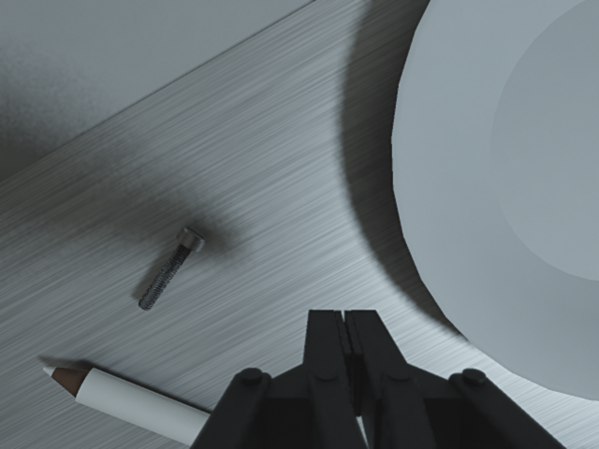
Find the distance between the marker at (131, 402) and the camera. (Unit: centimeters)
18.9
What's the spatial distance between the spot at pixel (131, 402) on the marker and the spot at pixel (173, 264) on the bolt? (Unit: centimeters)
6.1
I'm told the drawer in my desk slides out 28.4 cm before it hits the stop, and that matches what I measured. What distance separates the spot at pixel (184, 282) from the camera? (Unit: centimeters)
19.3
